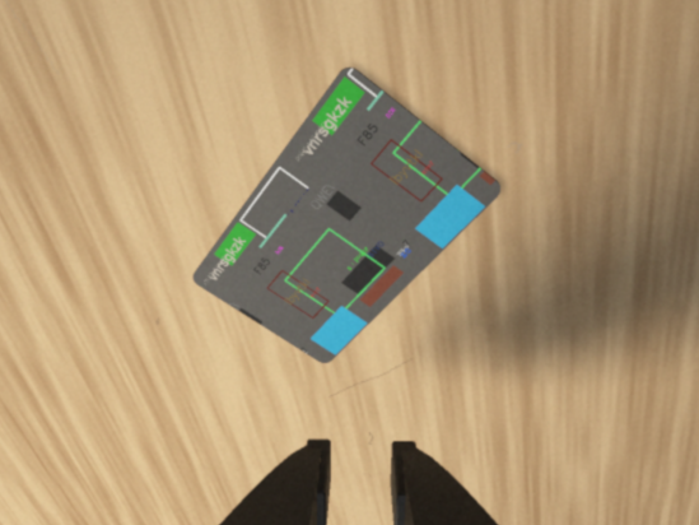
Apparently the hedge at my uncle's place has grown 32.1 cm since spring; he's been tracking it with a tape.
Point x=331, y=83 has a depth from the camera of 15.5 cm.
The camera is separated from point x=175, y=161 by 17.3 cm.
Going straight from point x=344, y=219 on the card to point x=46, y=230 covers 9.5 cm.
